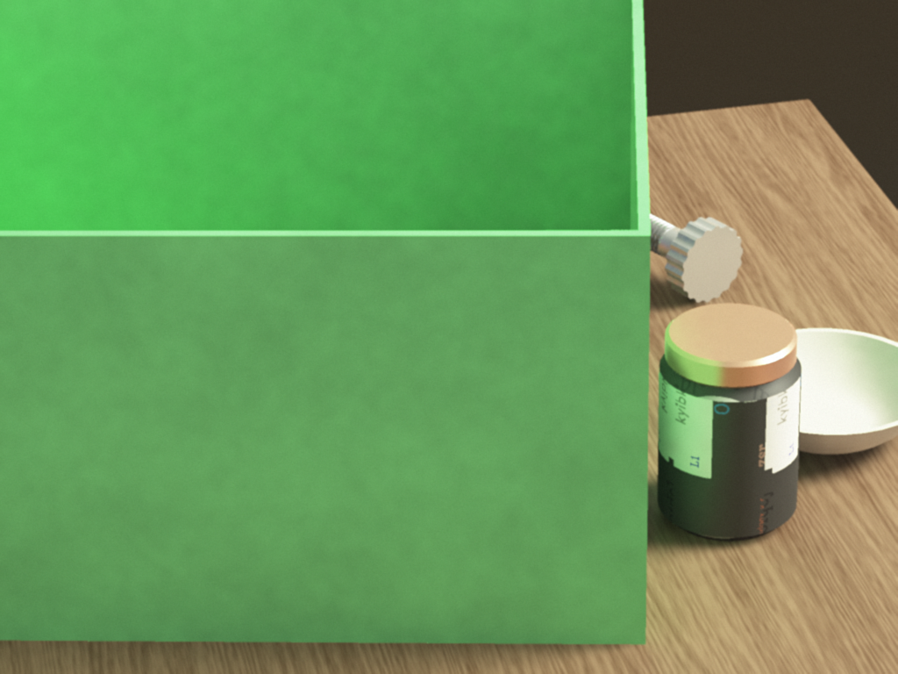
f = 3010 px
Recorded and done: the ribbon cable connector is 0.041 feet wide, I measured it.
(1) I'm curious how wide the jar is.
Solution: around 0.2 feet
